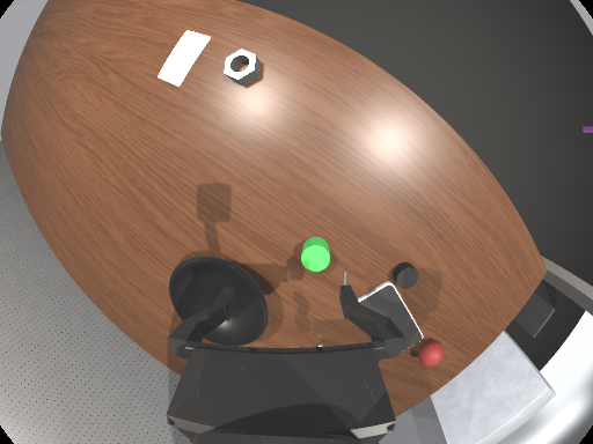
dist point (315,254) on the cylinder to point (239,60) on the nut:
10.2 inches
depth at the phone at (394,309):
11.4 inches
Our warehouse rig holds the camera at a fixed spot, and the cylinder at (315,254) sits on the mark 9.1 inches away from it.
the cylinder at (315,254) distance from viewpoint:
9.1 inches
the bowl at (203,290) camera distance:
11.4 inches
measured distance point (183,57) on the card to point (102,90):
7 inches
